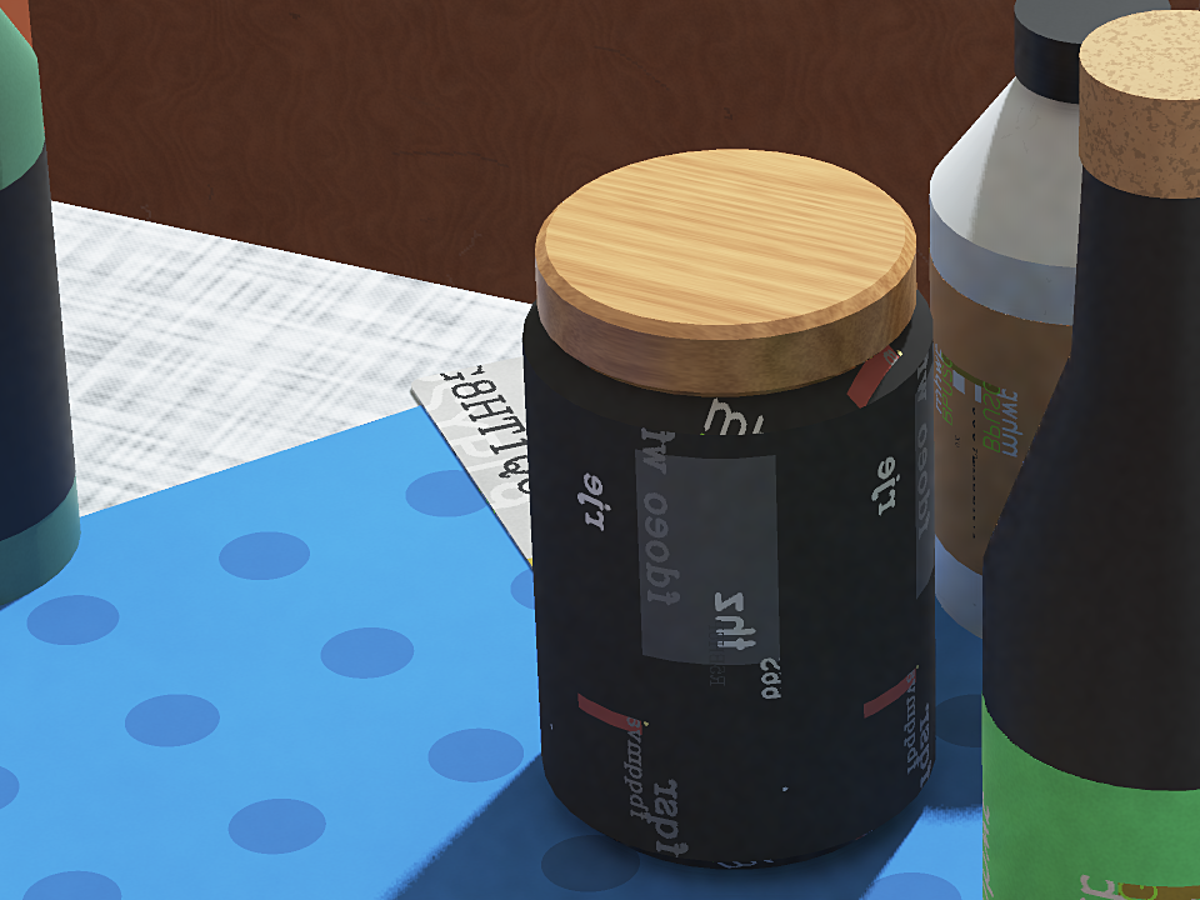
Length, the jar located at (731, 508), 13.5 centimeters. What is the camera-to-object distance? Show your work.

Real span = 13.5 cm (given)
Edge pixels: (726, 150), (732, 869)
Span in the image = √((732 − 726)² + (869 − 150)²) = 719 px
Focal length ≈ 6070 px
Depth = focal length × real span ÷ span in the image = 6070 × 13.5 ÷ 719 = 114.0 cm
